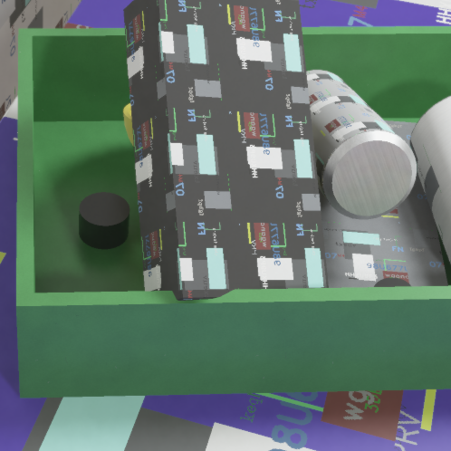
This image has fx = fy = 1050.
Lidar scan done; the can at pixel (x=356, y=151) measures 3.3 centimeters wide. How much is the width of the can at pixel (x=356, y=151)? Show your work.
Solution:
Physical size = 3.3 cm, as given
There's nothing to calculate: the width is 3.3 cm.
